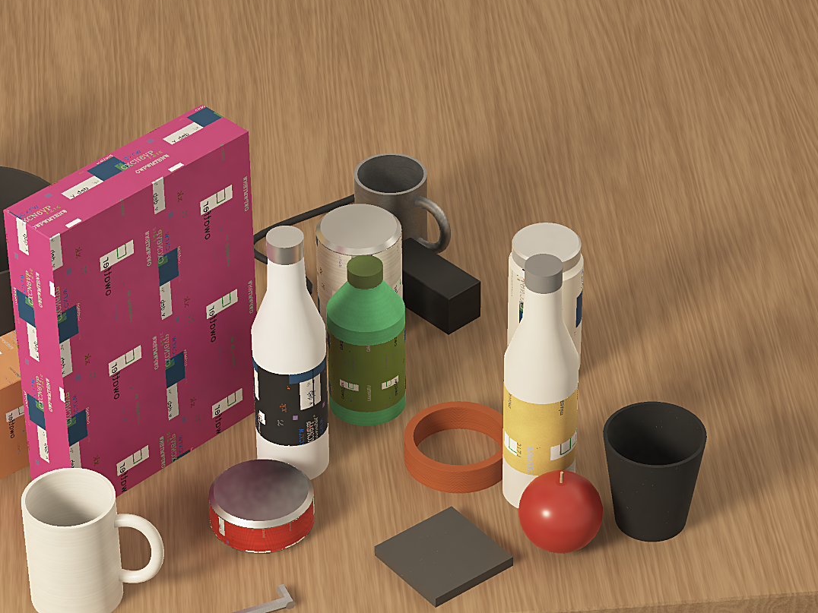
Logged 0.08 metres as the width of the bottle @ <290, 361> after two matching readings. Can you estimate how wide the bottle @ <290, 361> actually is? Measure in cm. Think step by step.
Physical span ≈ 8.0 cm (given)
Answer: 8.0 cm
